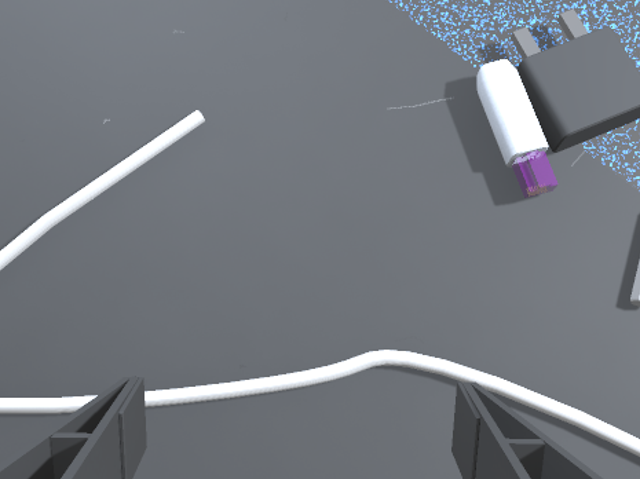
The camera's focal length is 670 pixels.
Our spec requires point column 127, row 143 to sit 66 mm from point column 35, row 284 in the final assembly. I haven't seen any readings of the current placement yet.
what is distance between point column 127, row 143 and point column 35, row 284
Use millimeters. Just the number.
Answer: 67
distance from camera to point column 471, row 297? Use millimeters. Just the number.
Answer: 254
